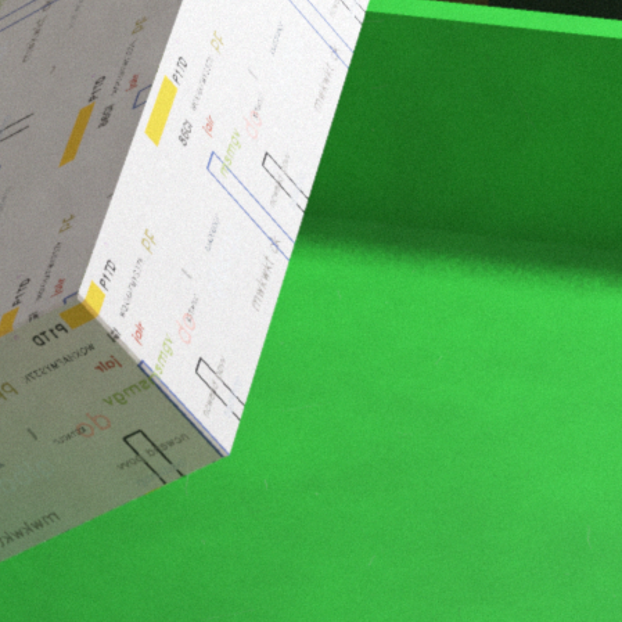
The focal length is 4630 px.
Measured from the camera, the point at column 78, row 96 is 1.168 metres away.
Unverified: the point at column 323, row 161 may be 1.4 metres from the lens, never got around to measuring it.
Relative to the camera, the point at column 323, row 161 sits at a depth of 1.428 metres.
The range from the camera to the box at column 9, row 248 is 1.127 metres.
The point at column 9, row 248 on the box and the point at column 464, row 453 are 0.229 metres apart.
